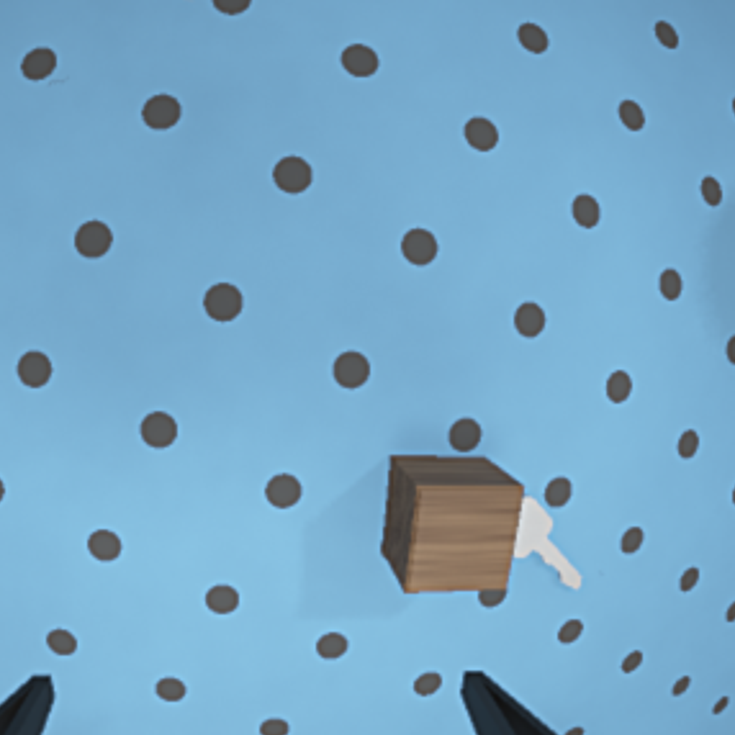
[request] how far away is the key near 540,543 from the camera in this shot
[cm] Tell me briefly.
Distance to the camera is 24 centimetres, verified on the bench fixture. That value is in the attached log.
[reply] The depth is 24 centimetres.
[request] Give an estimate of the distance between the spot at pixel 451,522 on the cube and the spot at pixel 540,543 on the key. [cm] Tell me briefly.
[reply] It comes to 7 centimetres.
